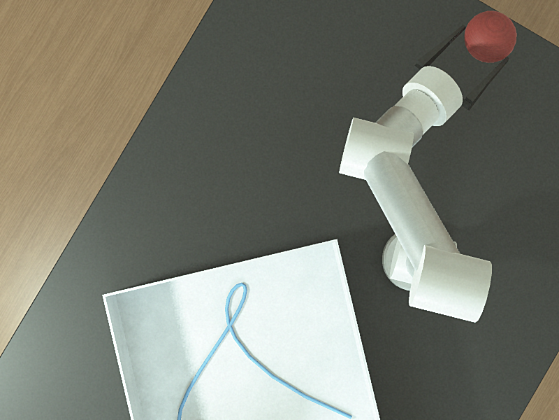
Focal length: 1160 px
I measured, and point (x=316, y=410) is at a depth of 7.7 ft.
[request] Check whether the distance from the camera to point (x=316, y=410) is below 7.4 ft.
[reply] no
